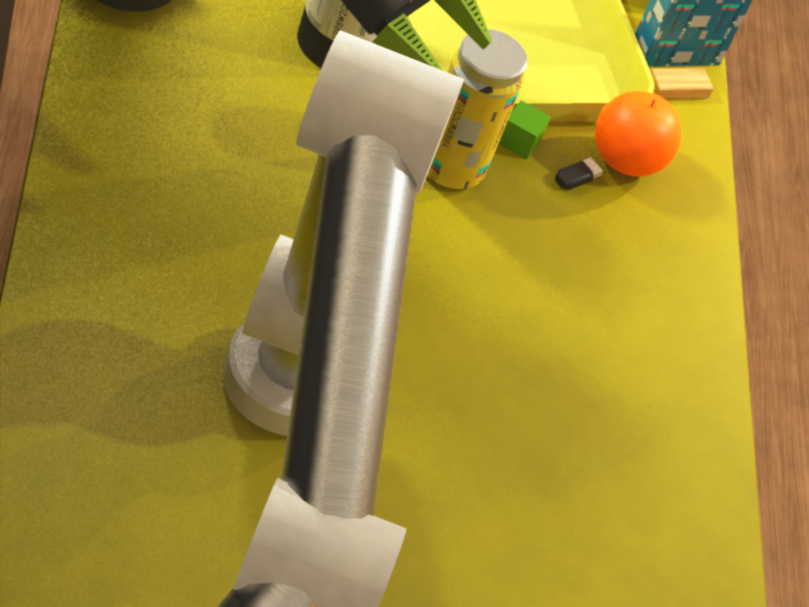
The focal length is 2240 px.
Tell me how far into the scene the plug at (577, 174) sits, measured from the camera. Around 2.12 meters.
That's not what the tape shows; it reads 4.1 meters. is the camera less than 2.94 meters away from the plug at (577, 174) No.
